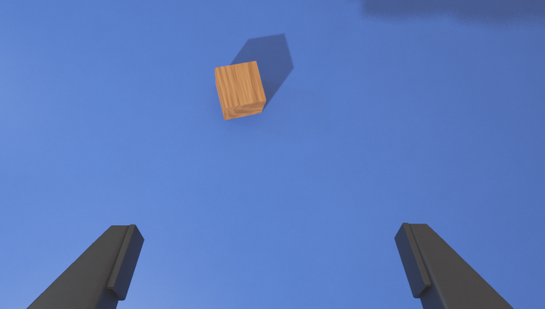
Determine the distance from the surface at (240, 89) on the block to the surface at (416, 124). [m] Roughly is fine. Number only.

0.22

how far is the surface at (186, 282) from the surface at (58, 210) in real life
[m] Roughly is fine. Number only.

0.14

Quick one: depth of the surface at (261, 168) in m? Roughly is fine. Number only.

0.33

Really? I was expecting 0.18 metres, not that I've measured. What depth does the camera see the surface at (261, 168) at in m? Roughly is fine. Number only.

0.33

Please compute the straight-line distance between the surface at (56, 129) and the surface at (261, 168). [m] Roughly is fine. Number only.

0.21

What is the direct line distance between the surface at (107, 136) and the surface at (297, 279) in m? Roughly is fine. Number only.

0.25

